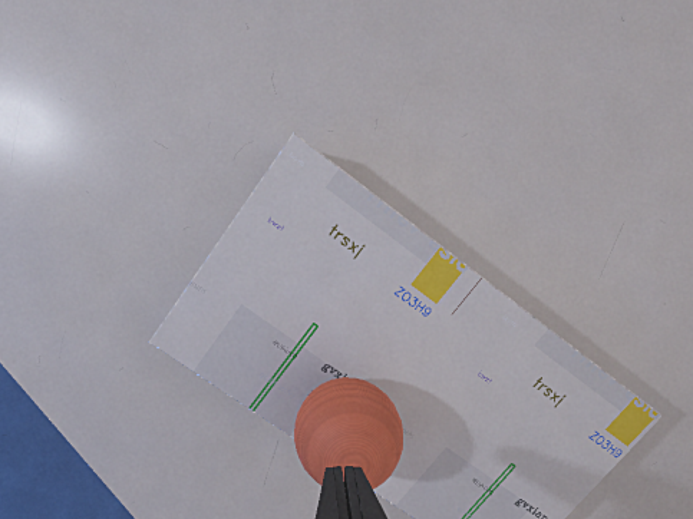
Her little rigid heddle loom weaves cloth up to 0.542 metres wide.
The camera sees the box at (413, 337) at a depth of 0.168 metres.
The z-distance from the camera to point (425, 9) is 0.185 metres.
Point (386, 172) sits 0.191 metres from the camera.
